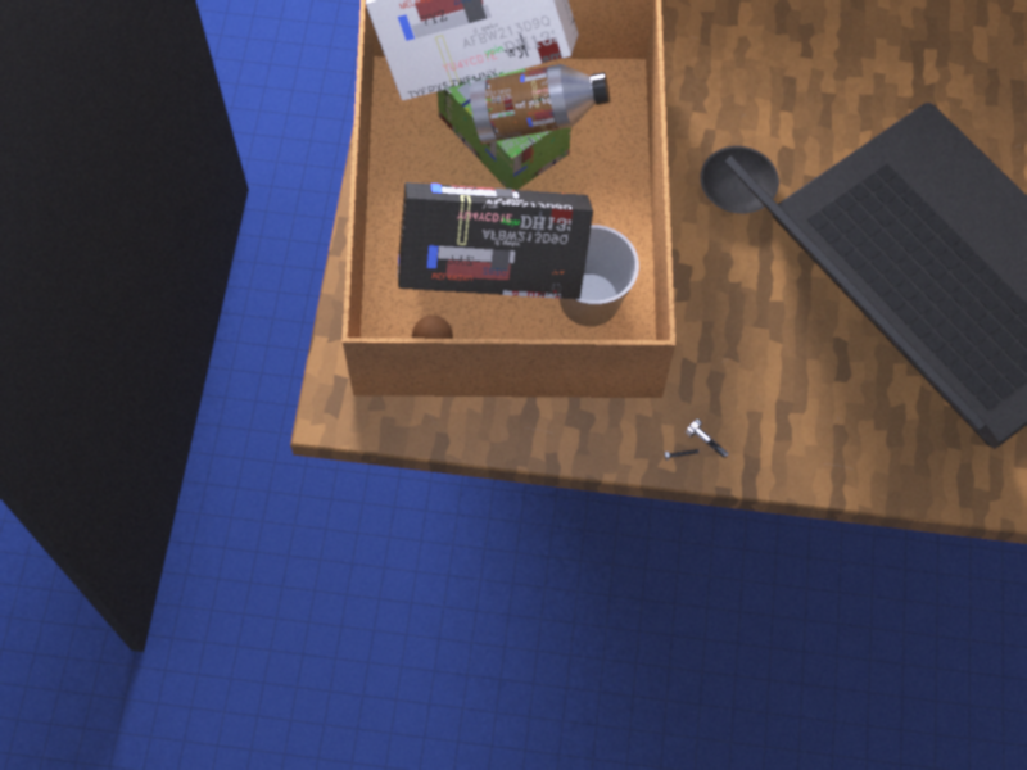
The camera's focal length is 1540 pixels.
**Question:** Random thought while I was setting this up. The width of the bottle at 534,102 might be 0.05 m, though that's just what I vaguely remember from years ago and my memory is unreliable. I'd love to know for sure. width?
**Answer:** Approx. 0.06 m.

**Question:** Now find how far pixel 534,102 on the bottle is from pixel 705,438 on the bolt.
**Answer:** Approx. 0.36 m.

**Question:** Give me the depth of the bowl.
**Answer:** Approx. 1.6 m.

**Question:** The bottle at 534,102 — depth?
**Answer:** Approx. 1.47 m.

